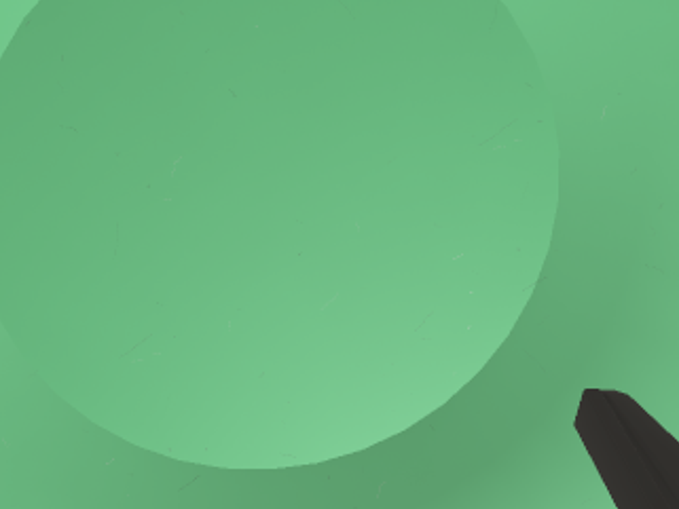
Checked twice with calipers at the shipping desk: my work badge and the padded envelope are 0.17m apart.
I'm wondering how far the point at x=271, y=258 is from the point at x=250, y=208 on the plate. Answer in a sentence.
The vector from the point at x=250, y=208 on the plate to the point at x=271, y=258 has a length of 0.015m.

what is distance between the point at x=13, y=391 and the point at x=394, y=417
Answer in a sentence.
The direct distance between the point at x=13, y=391 and the point at x=394, y=417 works out to 0.107m.

